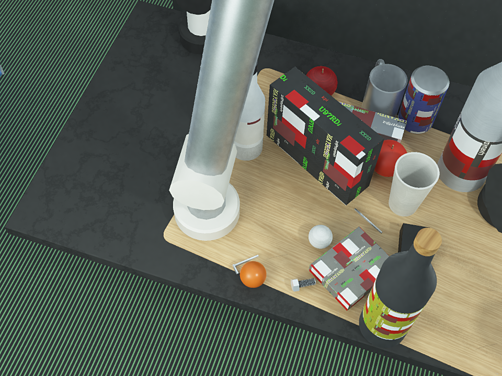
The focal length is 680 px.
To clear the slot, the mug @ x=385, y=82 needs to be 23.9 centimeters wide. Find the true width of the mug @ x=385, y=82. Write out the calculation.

Distance ≈ 120.4 cm
Endpoints: (367, 82), (403, 94)
Span in pixels = √((403 − 367)² + (94 − 82)²) = 38 px
Physical span = distance × span in pixels ÷ focal length = 120.4 × 38 ÷ 680 = 6.7 cm
